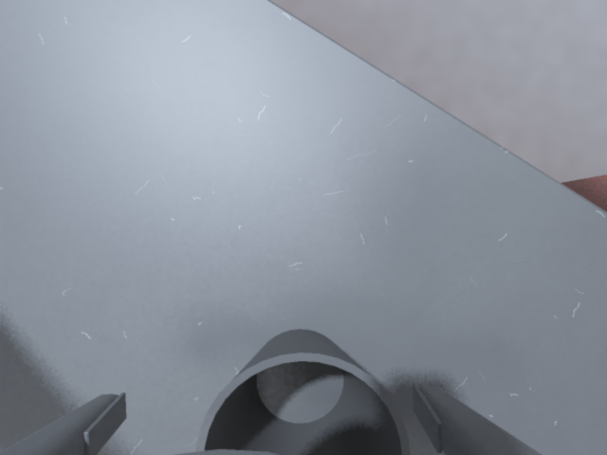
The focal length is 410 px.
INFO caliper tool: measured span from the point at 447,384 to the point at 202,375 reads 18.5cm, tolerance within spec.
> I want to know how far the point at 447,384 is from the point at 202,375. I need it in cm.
18.5cm
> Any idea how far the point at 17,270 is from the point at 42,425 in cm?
approx. 11.6cm
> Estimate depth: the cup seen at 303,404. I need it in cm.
approx. 30.5cm
